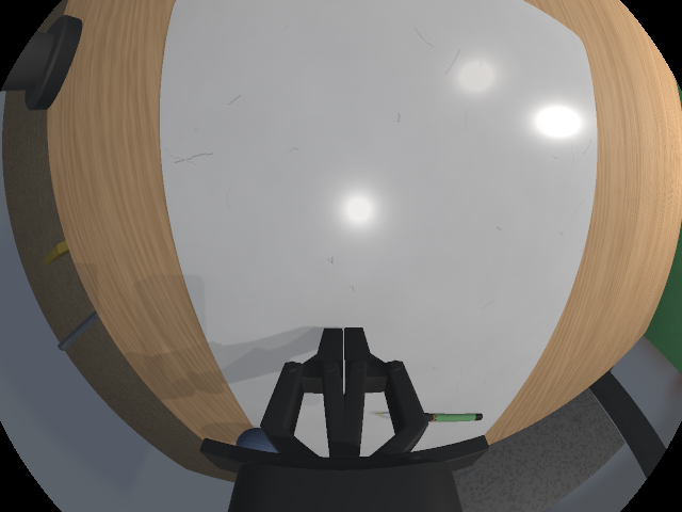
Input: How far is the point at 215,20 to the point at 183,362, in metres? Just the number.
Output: 0.218
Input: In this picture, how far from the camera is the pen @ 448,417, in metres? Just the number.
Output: 0.158
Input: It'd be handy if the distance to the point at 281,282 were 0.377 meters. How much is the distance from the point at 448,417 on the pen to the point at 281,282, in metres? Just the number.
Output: 0.184
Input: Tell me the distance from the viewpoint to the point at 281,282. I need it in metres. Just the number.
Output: 0.111
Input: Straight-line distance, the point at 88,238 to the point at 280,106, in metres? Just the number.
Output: 0.169
